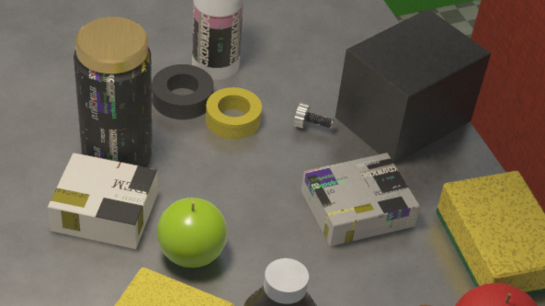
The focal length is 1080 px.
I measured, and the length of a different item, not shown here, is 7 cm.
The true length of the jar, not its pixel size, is 12.8 cm.
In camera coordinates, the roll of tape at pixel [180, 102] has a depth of 105 cm.
